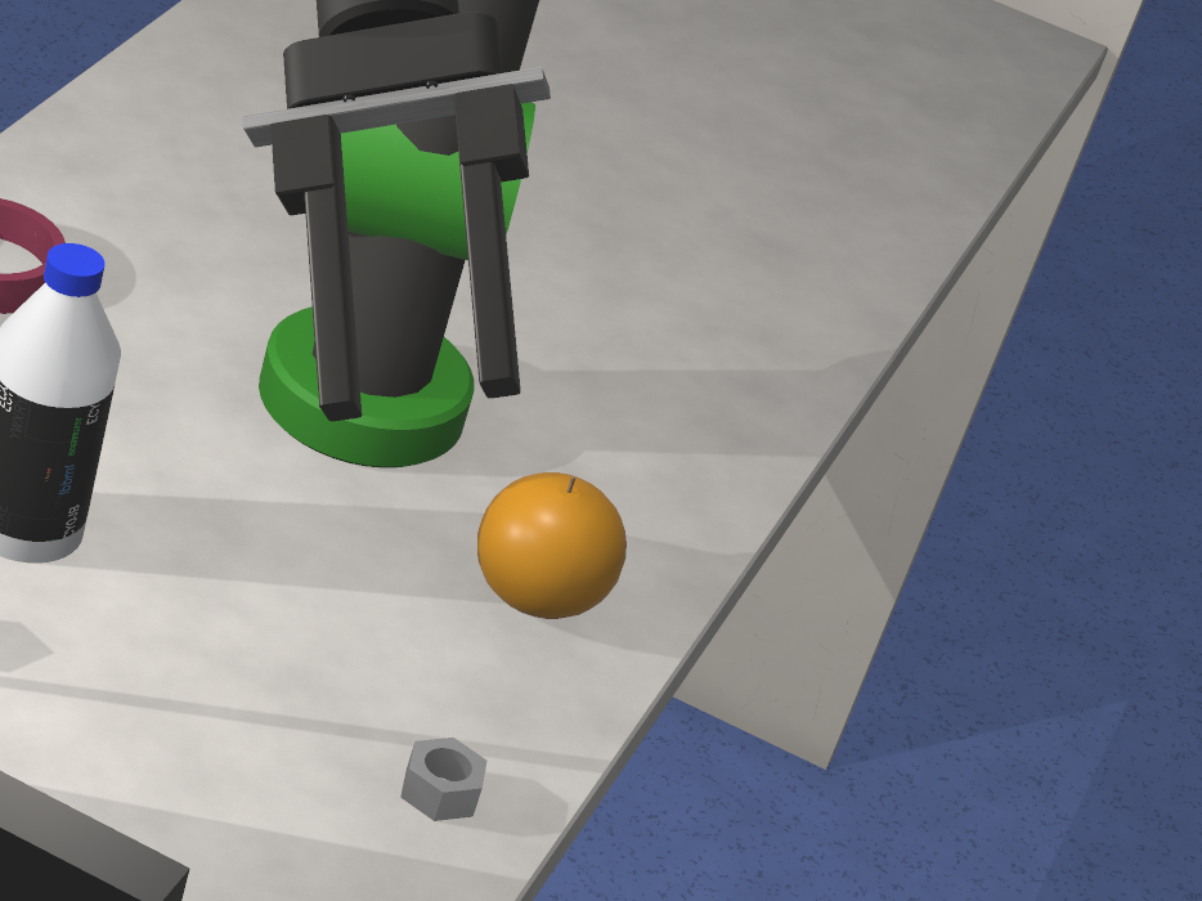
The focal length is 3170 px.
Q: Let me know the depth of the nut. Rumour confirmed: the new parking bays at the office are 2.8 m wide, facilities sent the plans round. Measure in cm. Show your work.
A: Real size ≈ 3.9 cm
Edges: (406, 768), (480, 790)
Apparent size = √((480 - 406)² + (790 - 768)²) = 77 px
Depth = focal length · real size / apparent size = 3170 · 3.9 / 77 = 160.6 cm
